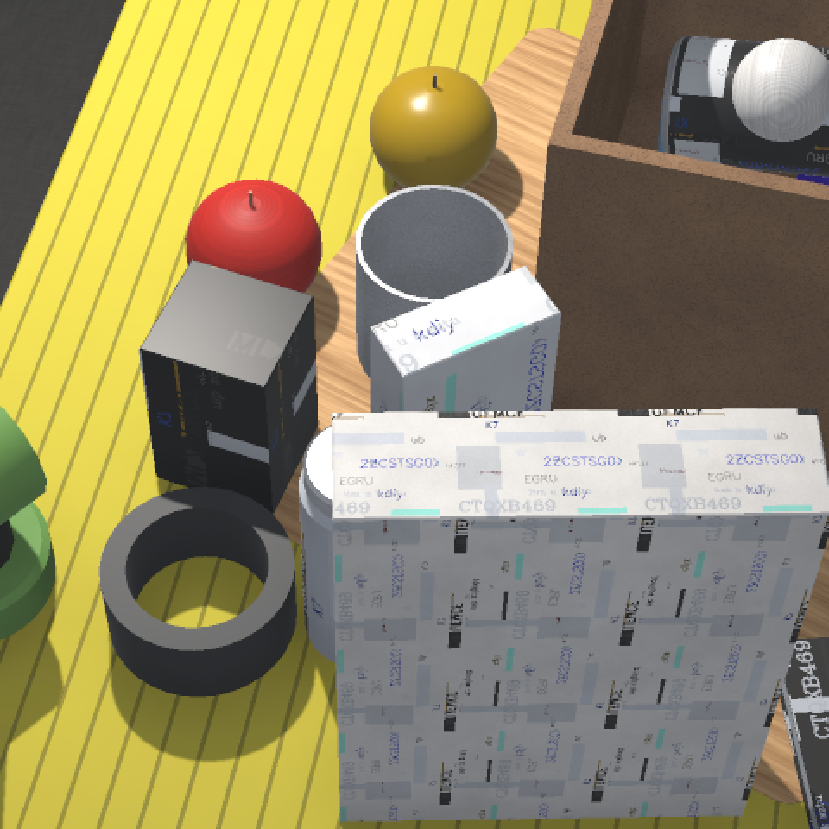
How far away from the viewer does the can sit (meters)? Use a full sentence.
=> The can sits 1.22 m from the camera.
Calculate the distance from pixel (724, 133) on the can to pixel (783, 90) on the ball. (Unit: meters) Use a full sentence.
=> Pixel (724, 133) on the can and pixel (783, 90) on the ball are 0.08 m apart.
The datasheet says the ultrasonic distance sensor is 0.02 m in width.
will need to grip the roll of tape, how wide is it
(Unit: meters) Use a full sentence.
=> The true width of the roll of tape is 0.1 m.
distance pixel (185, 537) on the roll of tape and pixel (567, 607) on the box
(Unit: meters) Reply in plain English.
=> Straight-line distance, pixel (185, 537) on the roll of tape to pixel (567, 607) on the box: 0.31 m.
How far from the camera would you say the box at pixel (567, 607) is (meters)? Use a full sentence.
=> The depth of the box at pixel (567, 607) is 0.93 m.
